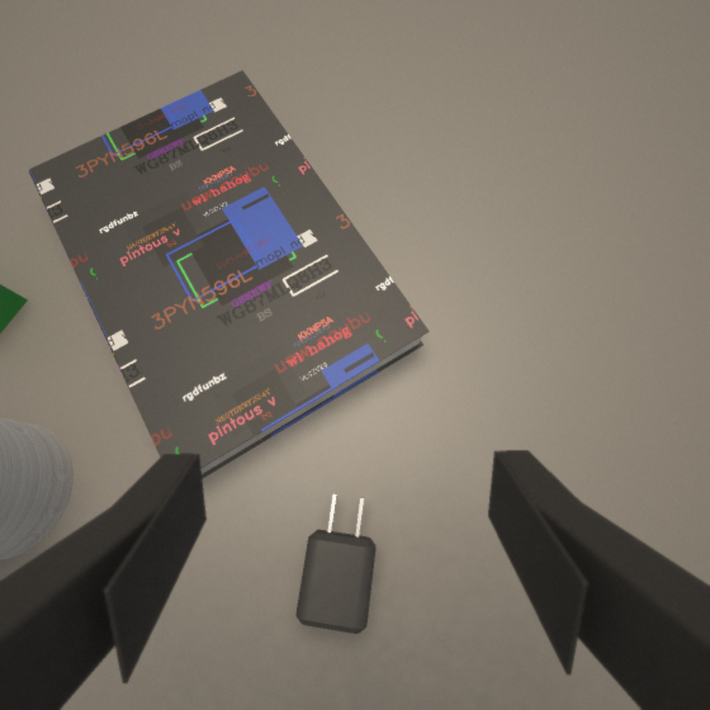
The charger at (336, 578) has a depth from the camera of 183mm.
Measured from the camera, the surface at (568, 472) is 213mm away.
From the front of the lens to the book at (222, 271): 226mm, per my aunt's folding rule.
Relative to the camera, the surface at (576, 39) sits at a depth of 299mm.
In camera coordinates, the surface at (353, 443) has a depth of 220mm.
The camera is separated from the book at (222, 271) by 226mm.
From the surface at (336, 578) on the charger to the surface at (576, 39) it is 370mm.
